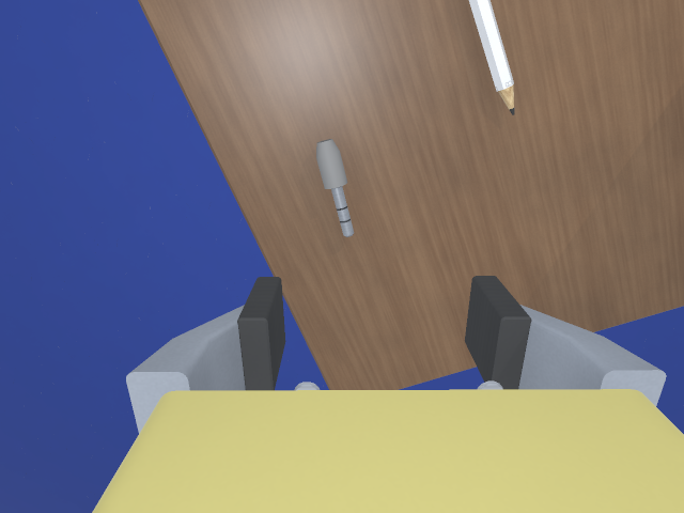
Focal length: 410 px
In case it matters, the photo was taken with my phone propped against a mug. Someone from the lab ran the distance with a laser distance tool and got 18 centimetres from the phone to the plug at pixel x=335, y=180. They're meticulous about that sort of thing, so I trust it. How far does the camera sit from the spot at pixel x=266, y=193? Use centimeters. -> roughly 19.4 centimeters
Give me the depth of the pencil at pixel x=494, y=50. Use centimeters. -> roughly 16.3 centimeters
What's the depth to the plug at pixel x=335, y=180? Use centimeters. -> 18 centimeters
